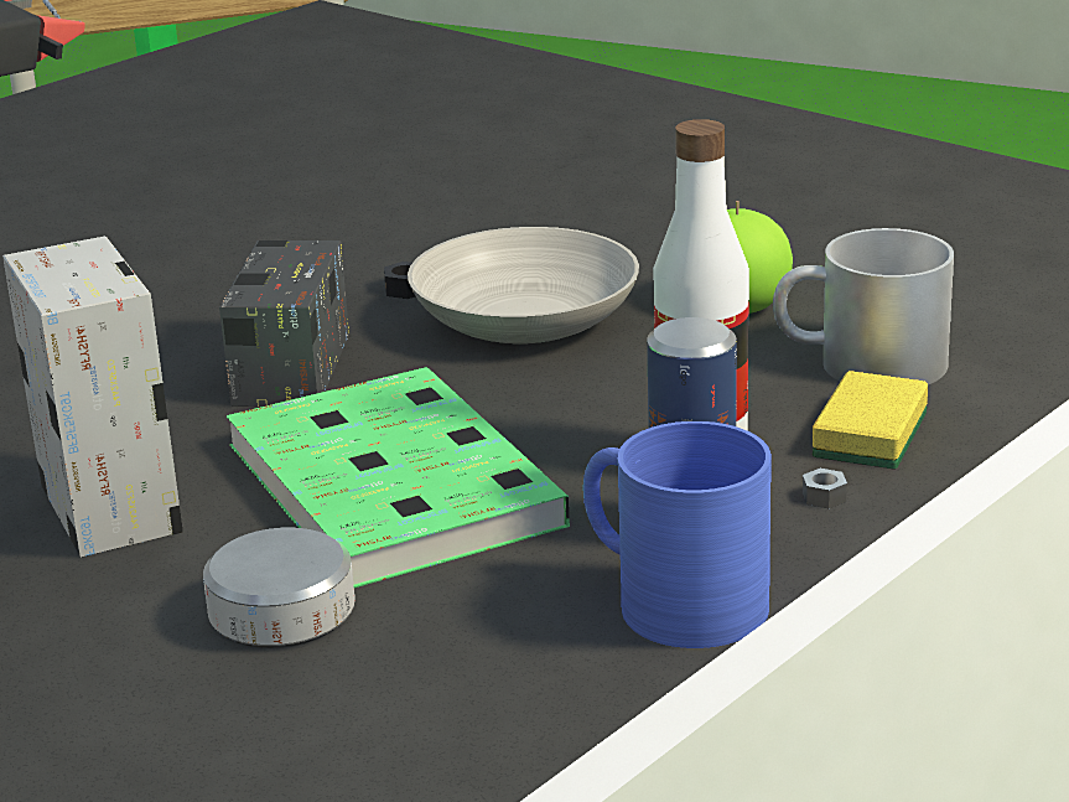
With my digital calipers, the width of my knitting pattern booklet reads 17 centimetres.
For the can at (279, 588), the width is 8 centimetres.
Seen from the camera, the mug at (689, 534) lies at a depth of 115 centimetres.
